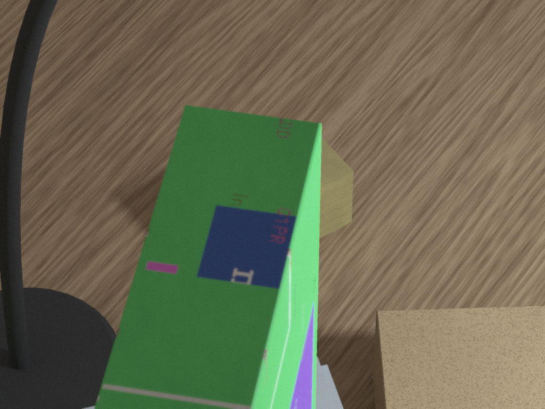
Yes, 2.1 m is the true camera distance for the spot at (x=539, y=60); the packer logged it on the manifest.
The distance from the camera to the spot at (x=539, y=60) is 2.1 m.
